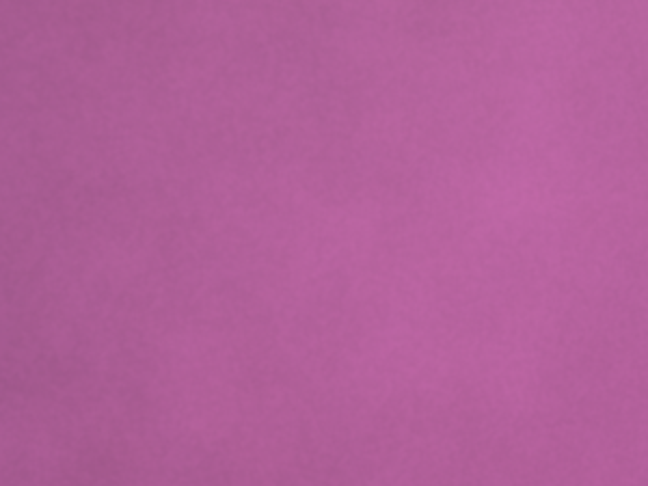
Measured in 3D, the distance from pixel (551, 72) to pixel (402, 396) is 4 cm.
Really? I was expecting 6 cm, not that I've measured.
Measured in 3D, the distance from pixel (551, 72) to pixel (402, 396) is 4 cm.
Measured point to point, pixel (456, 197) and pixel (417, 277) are 1 cm apart.
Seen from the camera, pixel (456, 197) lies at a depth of 13 cm.
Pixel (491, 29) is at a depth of 13 cm.
